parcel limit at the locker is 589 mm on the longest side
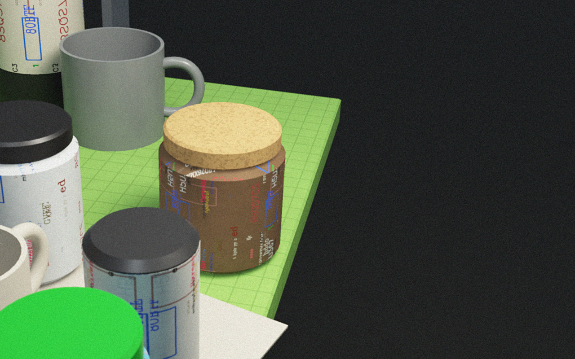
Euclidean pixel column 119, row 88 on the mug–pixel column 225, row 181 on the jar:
215 mm.
